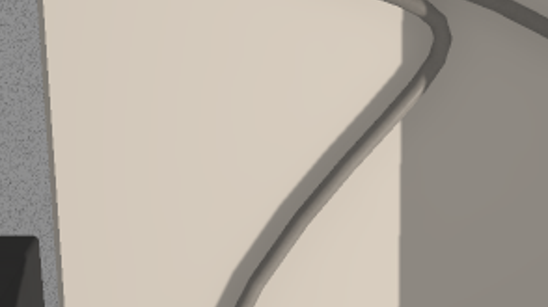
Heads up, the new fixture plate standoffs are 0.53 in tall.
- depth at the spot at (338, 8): 10.3 in.
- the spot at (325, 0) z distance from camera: 10.3 in.
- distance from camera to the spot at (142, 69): 10.4 in.
